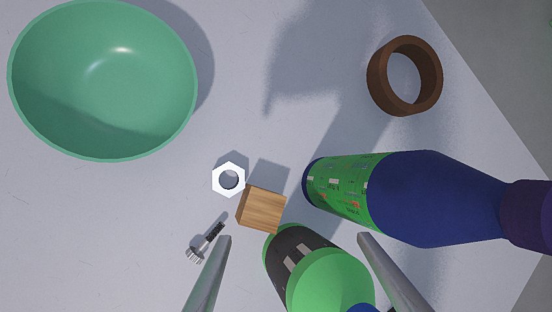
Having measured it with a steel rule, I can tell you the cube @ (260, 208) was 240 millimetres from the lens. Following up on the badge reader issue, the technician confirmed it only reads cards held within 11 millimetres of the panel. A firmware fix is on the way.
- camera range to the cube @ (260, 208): 240 millimetres
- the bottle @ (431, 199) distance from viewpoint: 133 millimetres
